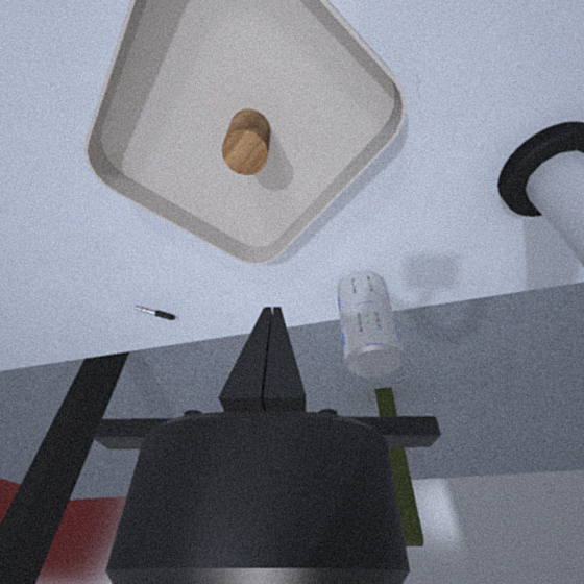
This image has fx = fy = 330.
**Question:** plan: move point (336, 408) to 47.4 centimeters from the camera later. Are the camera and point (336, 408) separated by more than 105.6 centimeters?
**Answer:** yes

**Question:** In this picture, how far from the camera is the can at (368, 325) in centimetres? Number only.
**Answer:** 37

